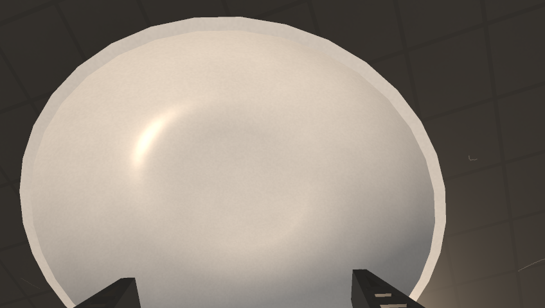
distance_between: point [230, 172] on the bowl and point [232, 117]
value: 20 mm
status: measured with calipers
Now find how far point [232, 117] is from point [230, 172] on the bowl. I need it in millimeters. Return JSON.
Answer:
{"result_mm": 20}
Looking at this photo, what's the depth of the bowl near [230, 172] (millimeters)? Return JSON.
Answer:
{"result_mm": 133}
